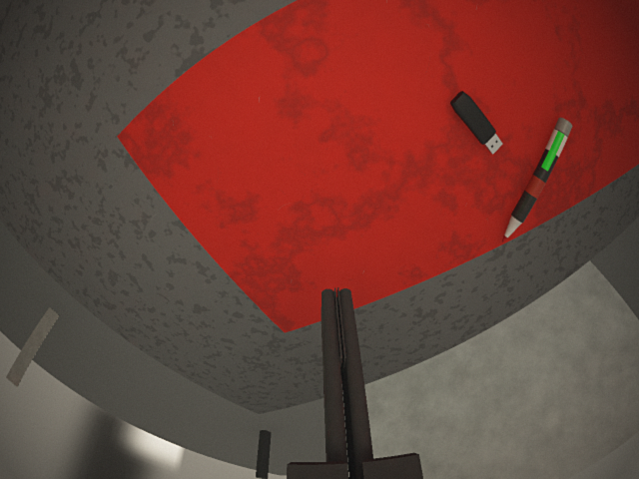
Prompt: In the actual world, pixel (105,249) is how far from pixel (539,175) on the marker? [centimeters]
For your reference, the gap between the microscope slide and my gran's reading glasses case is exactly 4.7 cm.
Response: About 40.4 cm.

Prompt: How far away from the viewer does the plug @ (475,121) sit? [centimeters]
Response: About 15.9 cm.

